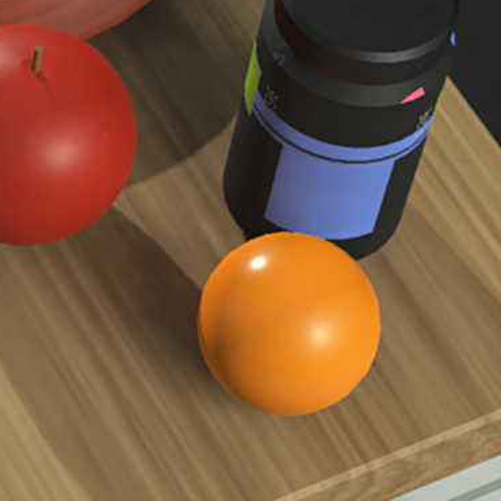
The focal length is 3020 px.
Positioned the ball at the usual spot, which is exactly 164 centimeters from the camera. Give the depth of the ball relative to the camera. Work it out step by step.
Distance from the camera ≈ 164.0 cm (from the question)
No estimate is needed, so the answer is 164.0 cm.
